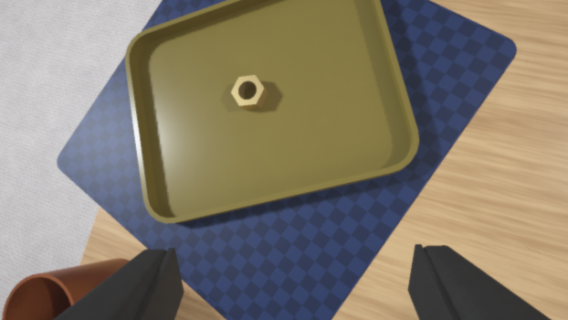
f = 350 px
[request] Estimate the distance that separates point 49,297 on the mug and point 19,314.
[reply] 3.1 centimeters
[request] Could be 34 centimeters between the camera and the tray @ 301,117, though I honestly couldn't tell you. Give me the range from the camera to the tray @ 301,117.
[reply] 37.2 centimeters
